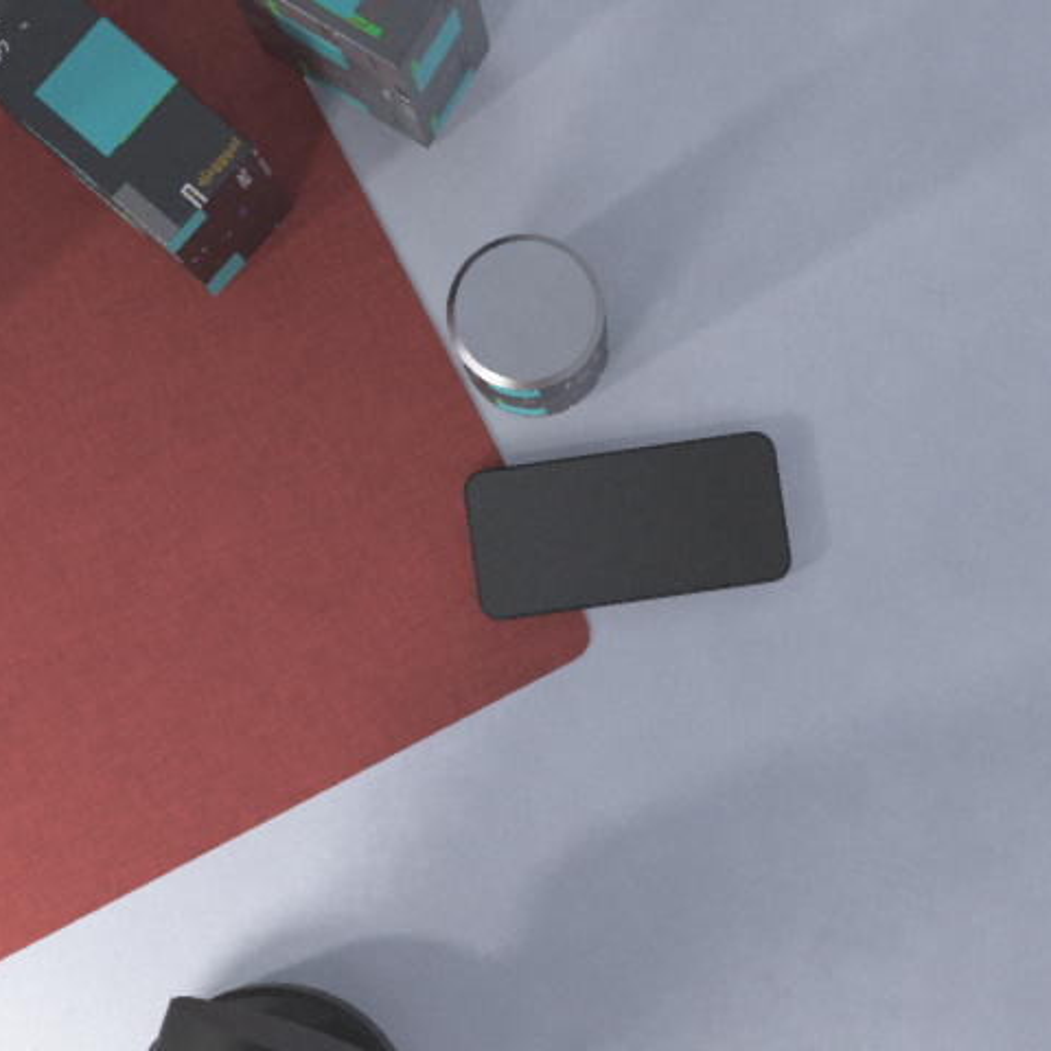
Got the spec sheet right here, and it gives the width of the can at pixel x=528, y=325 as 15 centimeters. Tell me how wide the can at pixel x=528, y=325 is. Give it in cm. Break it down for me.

Actual size: about 15.0 cm (from the question)
Answer: 15.0 cm
